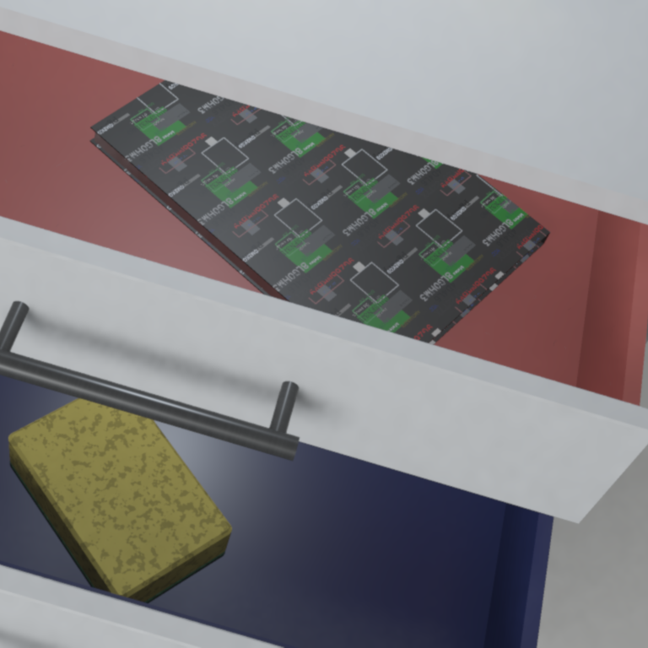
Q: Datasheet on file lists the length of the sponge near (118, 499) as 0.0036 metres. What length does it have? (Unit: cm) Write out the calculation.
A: 0.0036 metres can't be right, so I'll go by the picture.
Depth ≈ 66.3 cm
Opposite edges: (61, 407), (179, 583)
Size in pixels = sqrt((179 - 61)^2 + (583 - 407)^2) = 212 px
Focal length ≈ 1250 px
True size = depth * size in pixels / focal length = 66.3 * 212 / 1250 = 11.2 cm
